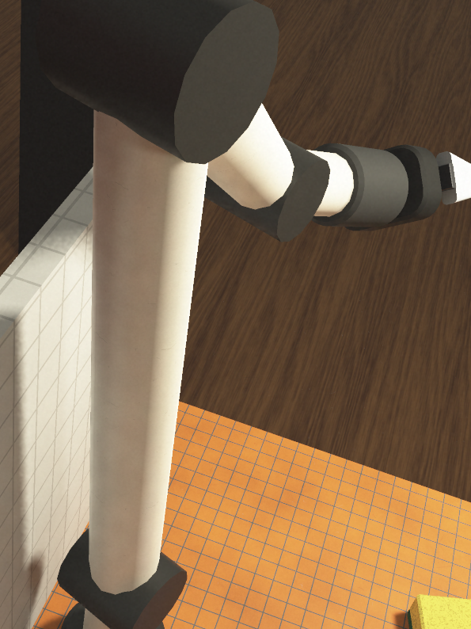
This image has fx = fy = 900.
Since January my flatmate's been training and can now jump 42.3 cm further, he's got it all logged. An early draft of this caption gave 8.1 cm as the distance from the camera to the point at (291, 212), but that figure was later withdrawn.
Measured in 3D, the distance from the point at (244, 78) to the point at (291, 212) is 25.1 cm.
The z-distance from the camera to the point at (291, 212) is 56 cm.
